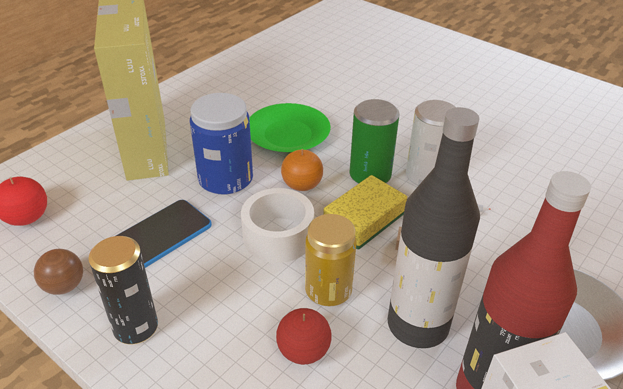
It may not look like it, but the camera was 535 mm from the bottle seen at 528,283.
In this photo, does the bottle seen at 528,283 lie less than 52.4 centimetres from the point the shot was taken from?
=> No.
